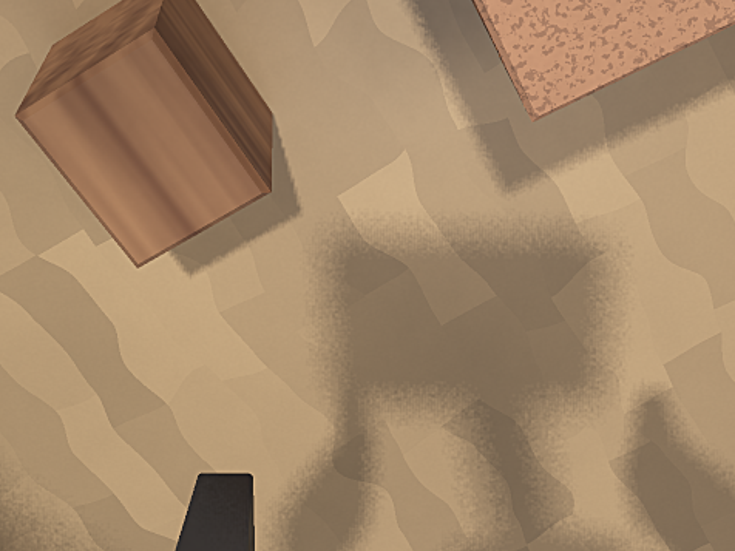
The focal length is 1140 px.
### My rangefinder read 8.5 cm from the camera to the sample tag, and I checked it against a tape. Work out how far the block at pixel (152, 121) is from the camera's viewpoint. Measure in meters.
0.178 metres

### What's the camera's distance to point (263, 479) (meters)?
0.263 metres

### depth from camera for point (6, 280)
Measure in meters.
0.232 metres

